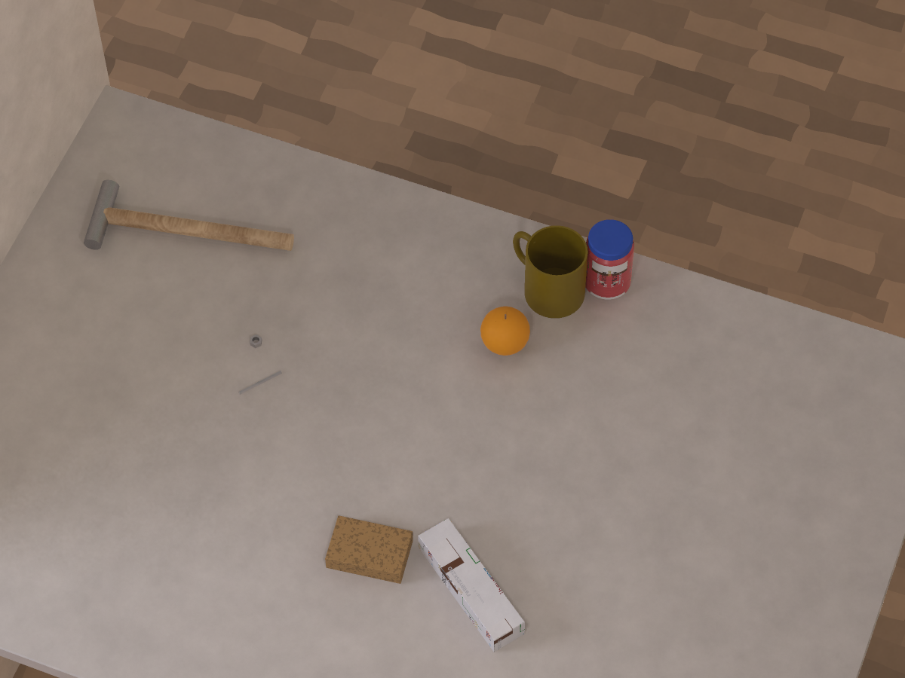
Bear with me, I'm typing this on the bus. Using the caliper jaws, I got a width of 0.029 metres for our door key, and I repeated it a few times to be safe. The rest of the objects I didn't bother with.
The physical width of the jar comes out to 0.06 metres.
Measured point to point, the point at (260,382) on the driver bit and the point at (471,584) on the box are 0.46 metres apart.
